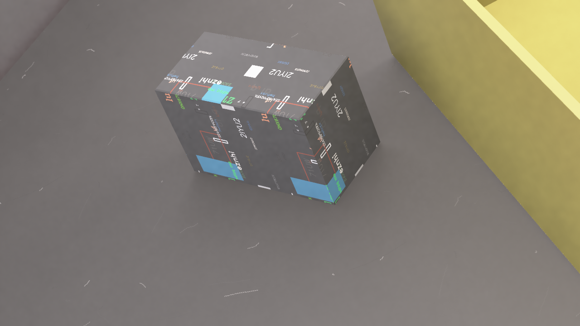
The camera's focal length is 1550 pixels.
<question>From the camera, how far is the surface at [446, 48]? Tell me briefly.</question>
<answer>94.5 cm, roughly.</answer>
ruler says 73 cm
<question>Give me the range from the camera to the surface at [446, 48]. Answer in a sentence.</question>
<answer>That's 73 cm.</answer>
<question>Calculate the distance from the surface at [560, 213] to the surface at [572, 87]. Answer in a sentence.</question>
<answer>It comes to 12.7 cm.</answer>
